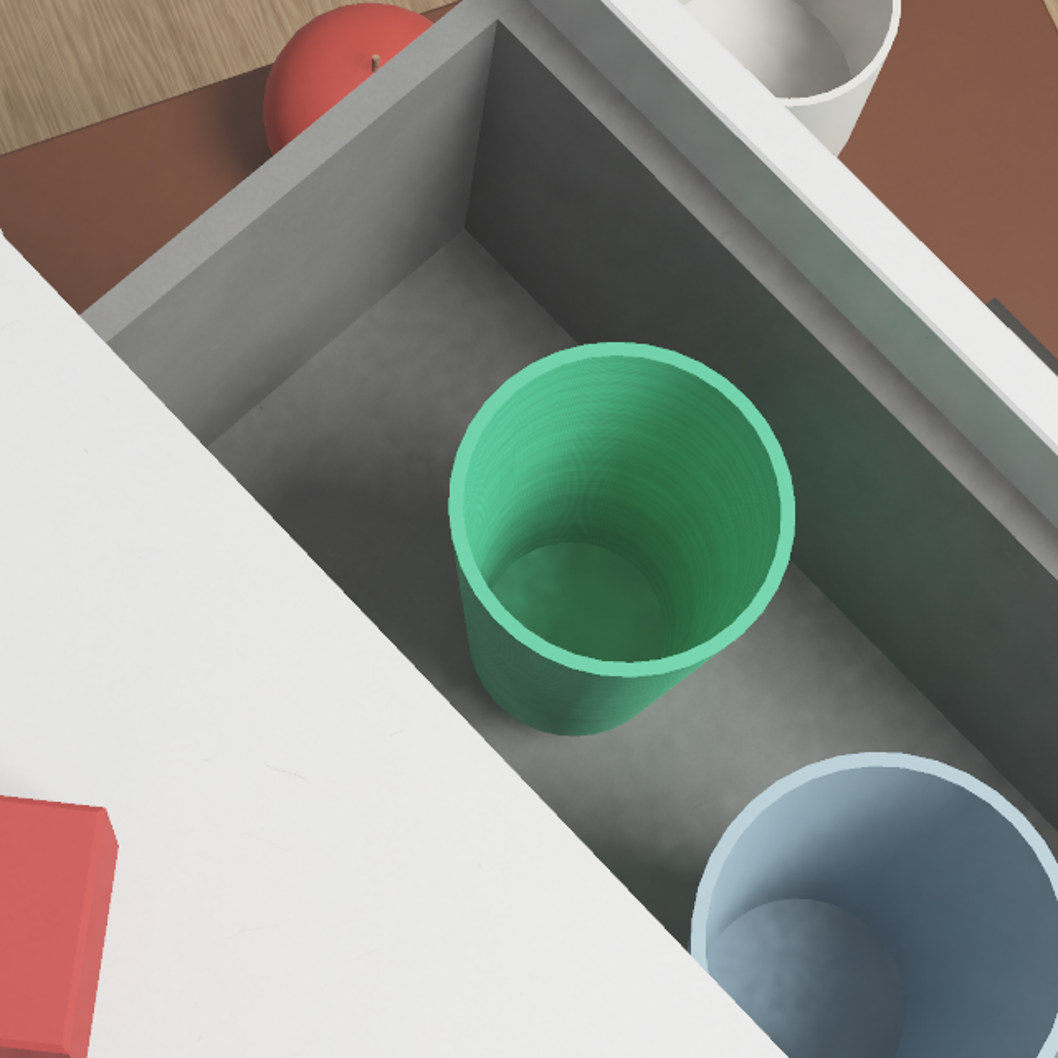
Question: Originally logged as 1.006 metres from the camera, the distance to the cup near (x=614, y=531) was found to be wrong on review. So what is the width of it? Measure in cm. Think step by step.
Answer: Depth ≈ 61.3 cm
Opposite edges: (466, 628), (755, 407)
Span in the image = sqrt((755 - 466)^2 + (628 - 407)^2) = 364 px
Focal length ≈ 2860 px
Physical span = depth * span in the image / focal length = 61.3 * 364 / 2860 = 7.8 cm
